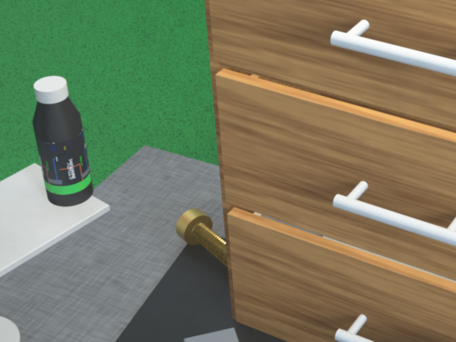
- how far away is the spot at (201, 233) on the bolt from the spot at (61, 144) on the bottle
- approx 21.7 cm
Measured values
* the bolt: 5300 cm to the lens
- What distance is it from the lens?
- 5300 cm can't be right. It looks like about 115.1 cm.
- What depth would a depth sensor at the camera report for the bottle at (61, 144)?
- Roughly 99.3 cm.
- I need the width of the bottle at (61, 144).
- I'd put it at 4.4 cm.
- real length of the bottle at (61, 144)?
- It measures roughly 13.3 cm.
